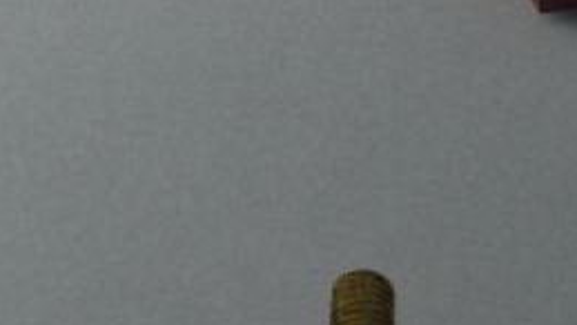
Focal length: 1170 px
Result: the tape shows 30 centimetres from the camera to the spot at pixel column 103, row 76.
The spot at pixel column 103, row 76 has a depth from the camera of 30 centimetres.
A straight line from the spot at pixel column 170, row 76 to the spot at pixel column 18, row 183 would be 5 centimetres long.
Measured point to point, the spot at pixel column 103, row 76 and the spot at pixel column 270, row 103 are 5 centimetres apart.
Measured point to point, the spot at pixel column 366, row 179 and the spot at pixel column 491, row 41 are 6 centimetres apart.
